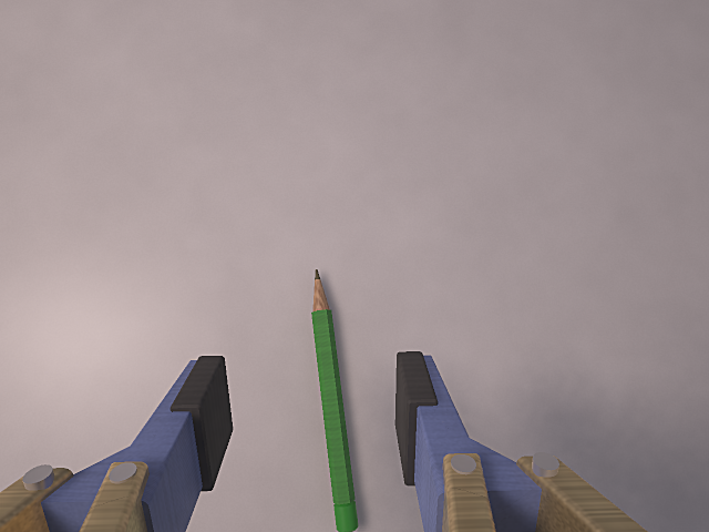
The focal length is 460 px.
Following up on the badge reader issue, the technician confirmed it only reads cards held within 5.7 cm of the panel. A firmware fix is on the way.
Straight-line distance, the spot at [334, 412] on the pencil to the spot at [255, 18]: 21.7 cm.
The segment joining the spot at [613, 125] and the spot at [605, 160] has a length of 2.2 cm.
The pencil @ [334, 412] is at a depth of 20.8 cm.
